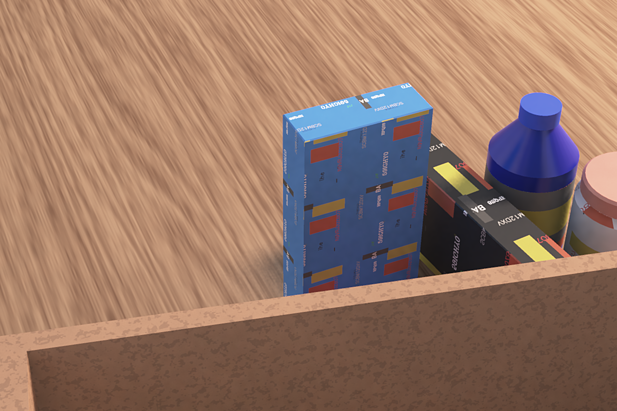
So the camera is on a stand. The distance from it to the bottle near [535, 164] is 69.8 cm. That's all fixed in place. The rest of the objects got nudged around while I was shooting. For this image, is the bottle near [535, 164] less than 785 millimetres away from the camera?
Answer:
yep
